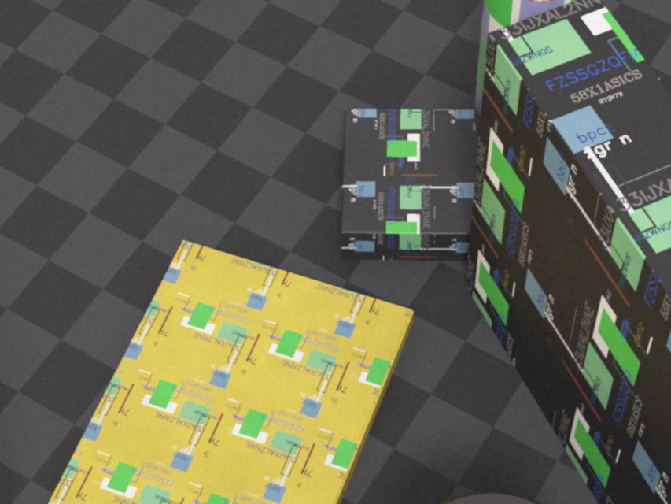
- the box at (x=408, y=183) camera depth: 0.875 metres
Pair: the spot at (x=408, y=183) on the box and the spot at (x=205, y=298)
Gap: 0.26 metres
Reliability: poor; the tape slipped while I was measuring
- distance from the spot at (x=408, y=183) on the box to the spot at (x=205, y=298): 0.128 metres
